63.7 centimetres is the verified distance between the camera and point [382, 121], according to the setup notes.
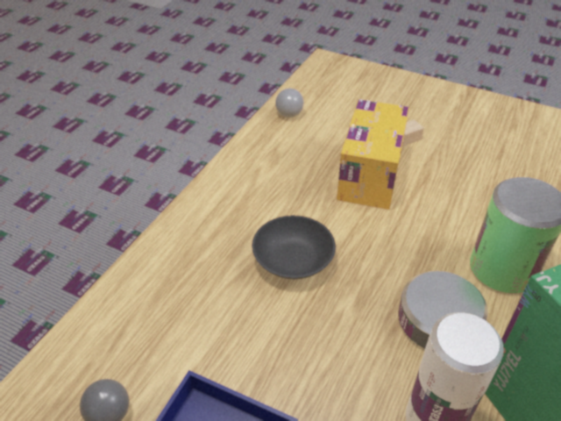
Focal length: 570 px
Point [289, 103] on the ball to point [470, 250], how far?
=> 29.1 centimetres
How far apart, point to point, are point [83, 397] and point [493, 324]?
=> I get 35.8 centimetres.
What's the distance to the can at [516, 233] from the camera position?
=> It's 49.6 centimetres away.
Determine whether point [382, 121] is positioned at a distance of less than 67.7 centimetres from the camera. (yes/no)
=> yes
